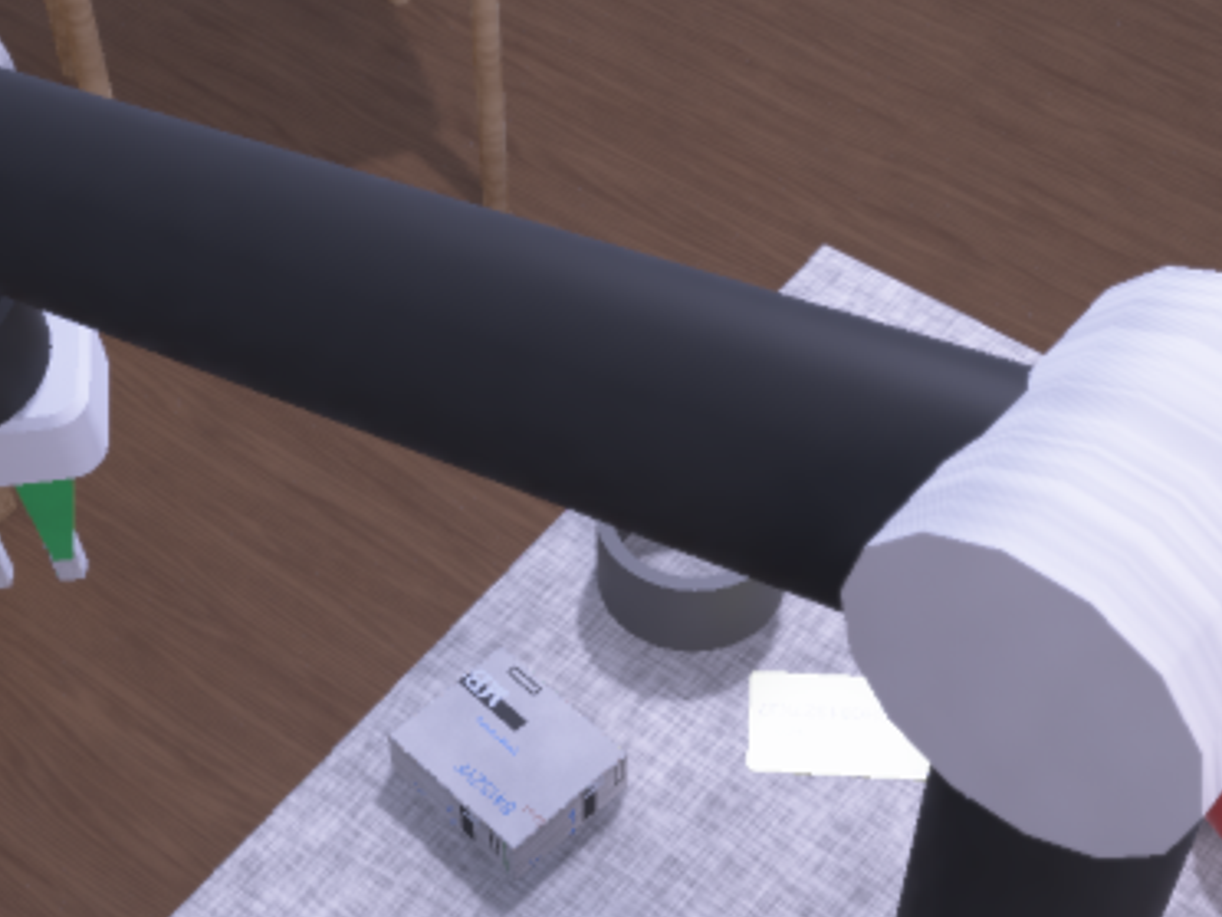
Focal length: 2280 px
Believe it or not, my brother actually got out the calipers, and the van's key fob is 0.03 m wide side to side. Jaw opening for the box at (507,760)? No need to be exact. 0.08 m
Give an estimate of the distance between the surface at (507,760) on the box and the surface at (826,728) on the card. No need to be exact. 0.15 m
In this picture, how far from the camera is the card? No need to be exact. 1.04 m
